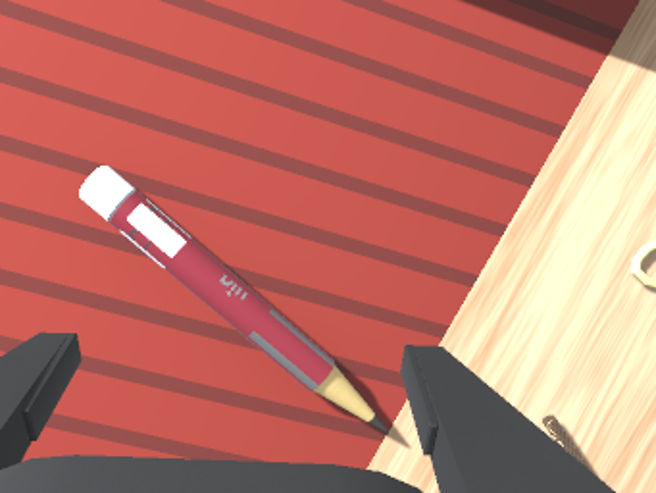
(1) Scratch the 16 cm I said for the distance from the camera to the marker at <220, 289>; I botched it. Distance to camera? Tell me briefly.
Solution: Close to 17.8 cm.
